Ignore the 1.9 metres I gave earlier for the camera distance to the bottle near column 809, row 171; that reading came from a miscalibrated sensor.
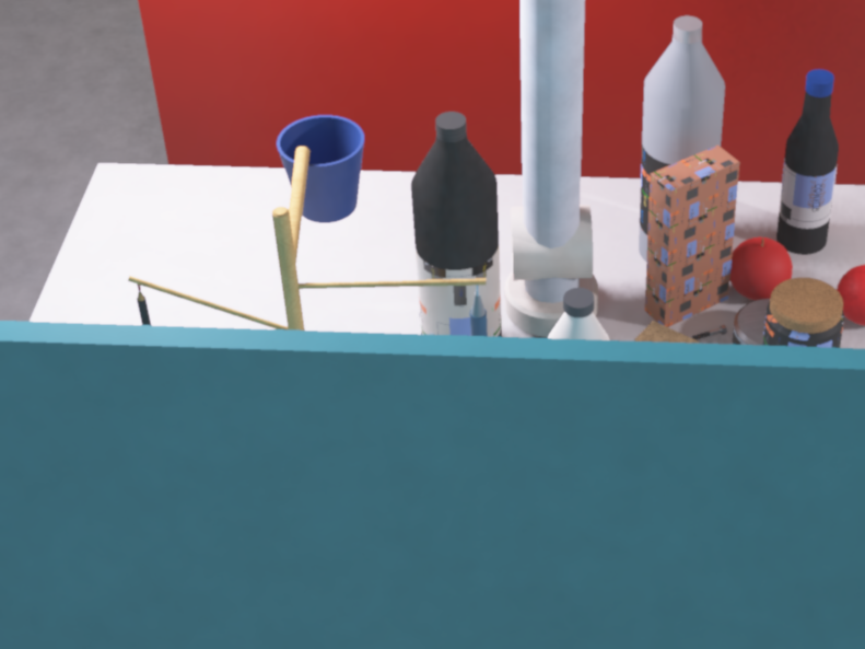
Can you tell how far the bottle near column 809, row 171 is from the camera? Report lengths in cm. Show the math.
Real size ≈ 5.9 cm
Edge pixels: (784, 159), (836, 164)
Size in the image = √((836 − 784)² + (164 − 159)²) = 52 px
Focal length ≈ 1670 px
Distance = focal length × real size ÷ size in the image = 1670 × 5.9 ÷ 52 = 189.5 cm
